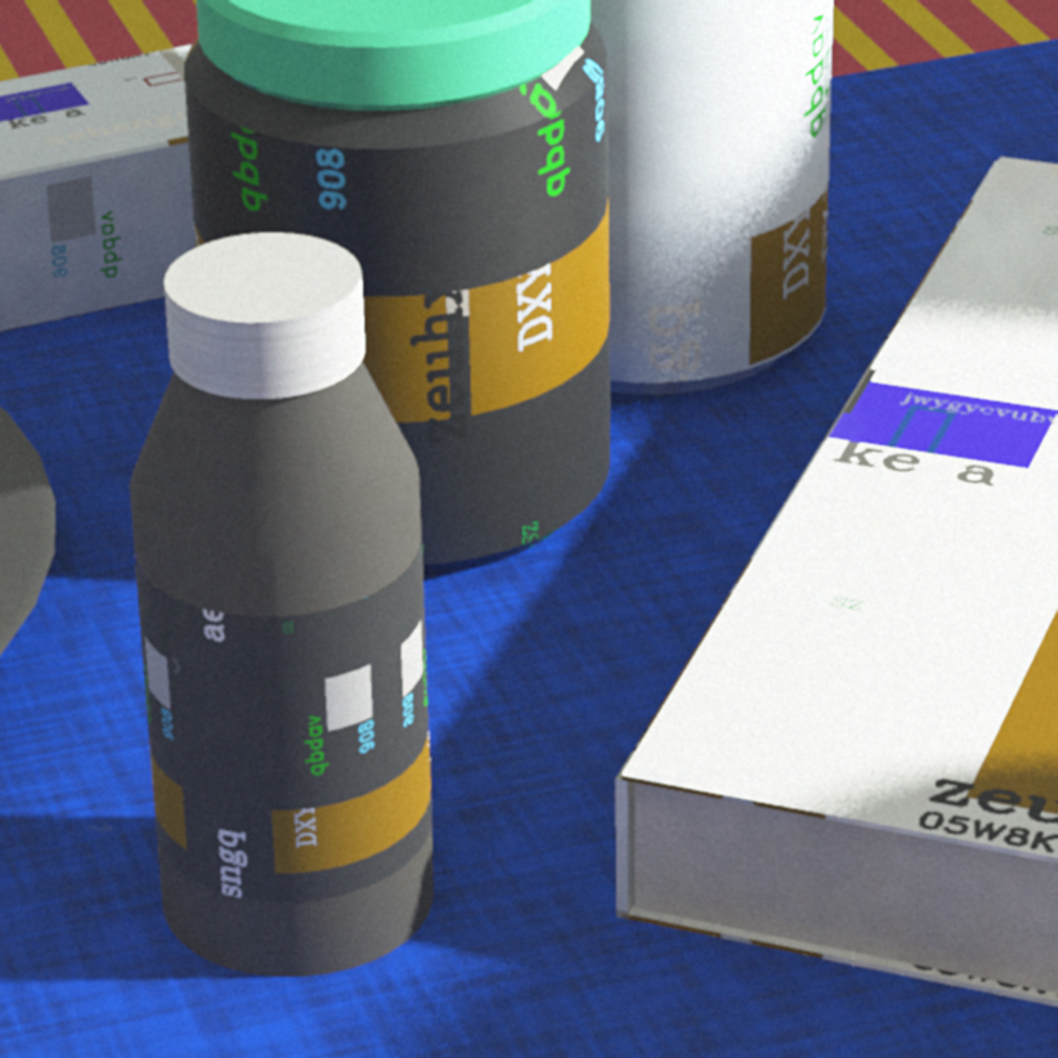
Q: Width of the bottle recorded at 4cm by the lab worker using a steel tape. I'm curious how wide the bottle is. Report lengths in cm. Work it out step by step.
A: Physical size = 4.0 cm, as given
No estimate is needed, so the answer is 4.0 cm.
